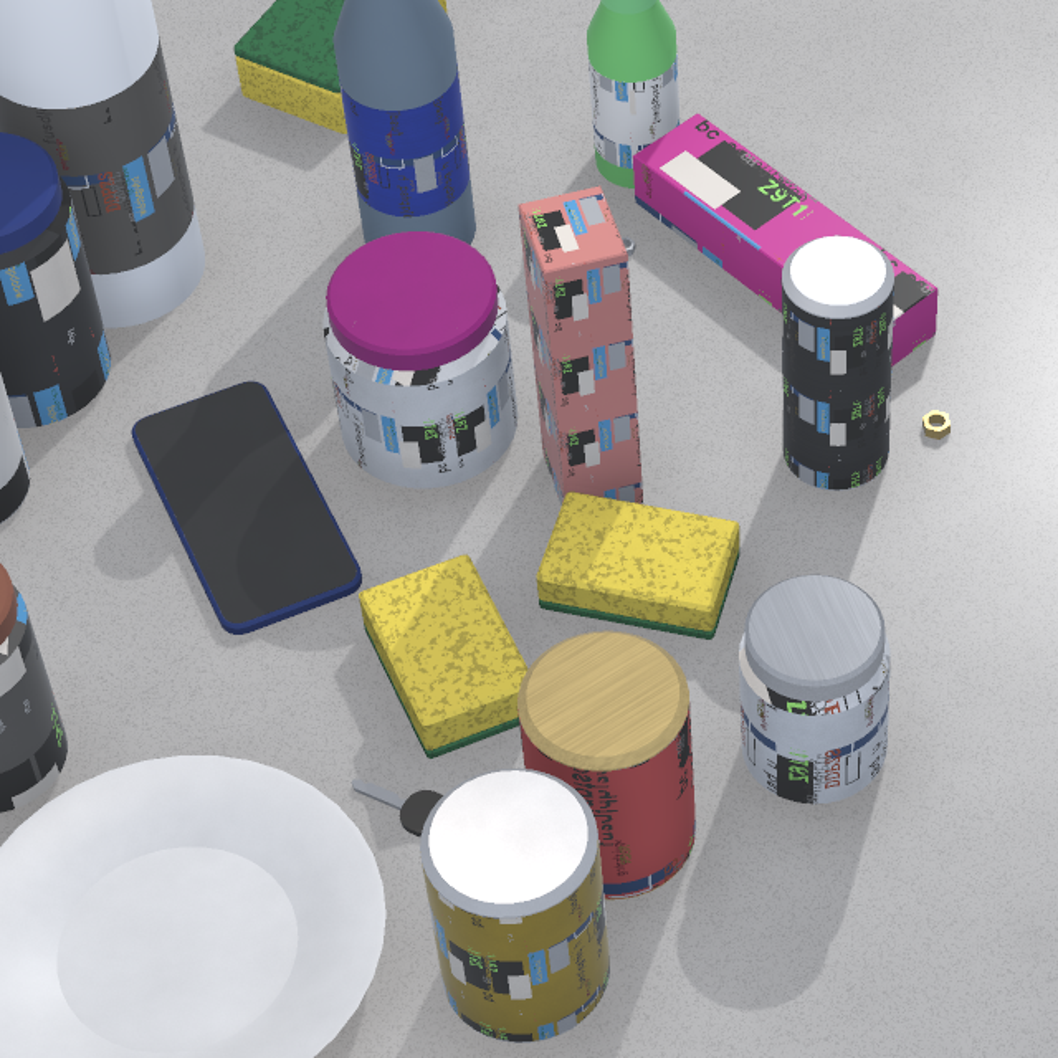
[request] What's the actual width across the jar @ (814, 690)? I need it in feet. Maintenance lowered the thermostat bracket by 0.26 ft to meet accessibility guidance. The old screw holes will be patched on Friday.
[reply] 0.2
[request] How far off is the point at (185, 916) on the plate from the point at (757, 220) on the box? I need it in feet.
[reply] 1.6
